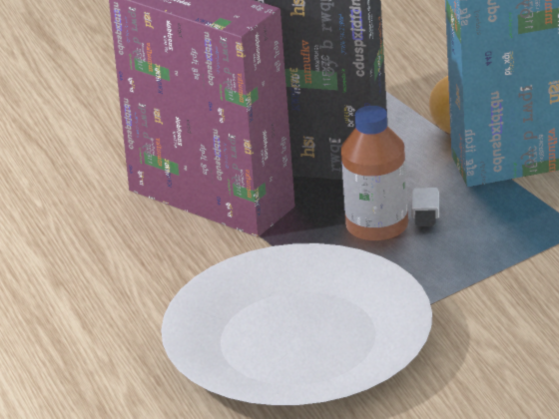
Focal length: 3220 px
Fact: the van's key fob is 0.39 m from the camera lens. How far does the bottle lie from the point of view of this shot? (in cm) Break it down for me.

Physical size ~ 13.2 cm
Edges: (370, 106), (378, 239)
Apparent size = sqrt((378 - 370)**2 + (239 - 106)**2) = 133 px
Depth = focal length * physical size / apparent size = 3220 * 13.2 / 133 = 319.6 cm
